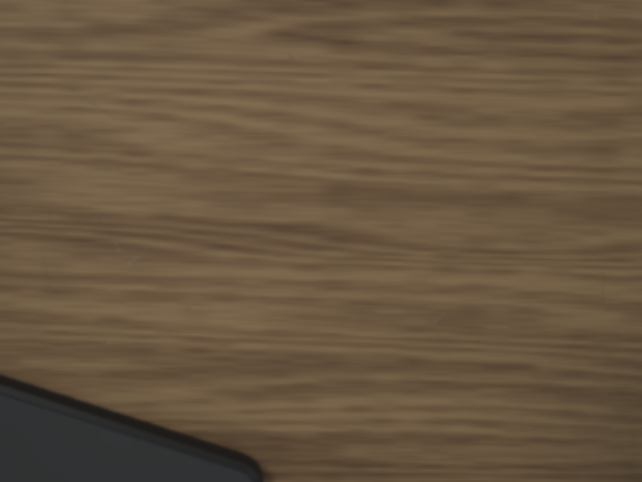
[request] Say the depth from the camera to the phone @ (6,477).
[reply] around 0.198 m
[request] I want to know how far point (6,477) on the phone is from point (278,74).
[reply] around 0.149 m
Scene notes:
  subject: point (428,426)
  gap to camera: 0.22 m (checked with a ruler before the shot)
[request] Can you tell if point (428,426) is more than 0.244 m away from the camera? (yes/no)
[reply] no
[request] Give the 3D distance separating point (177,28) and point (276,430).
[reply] around 0.134 m
